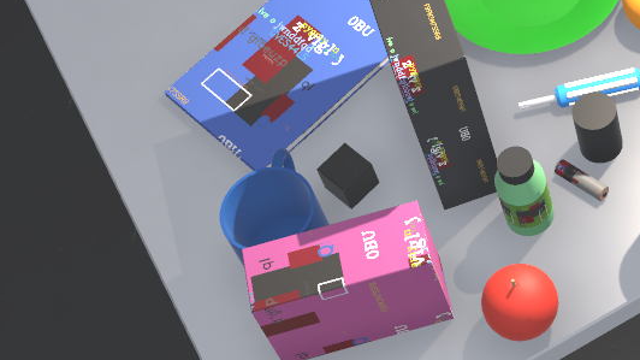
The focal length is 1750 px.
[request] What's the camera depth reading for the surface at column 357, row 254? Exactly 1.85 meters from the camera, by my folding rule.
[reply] 1.85 meters
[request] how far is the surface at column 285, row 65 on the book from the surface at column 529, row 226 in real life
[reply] 0.4 meters
